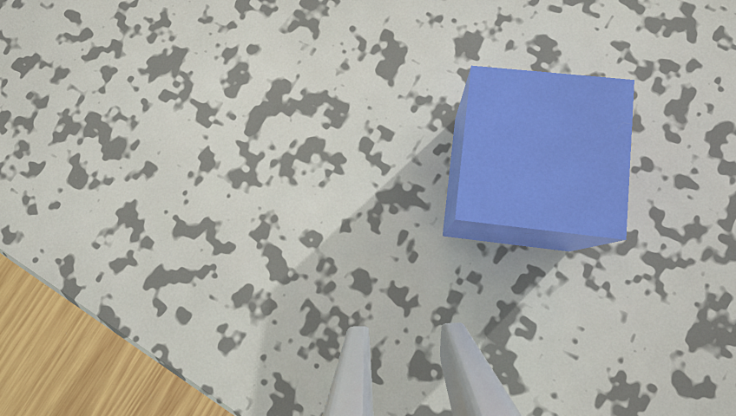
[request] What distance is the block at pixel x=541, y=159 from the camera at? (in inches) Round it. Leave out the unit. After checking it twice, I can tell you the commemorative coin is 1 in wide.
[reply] 4
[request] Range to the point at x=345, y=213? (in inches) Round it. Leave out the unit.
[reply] 6
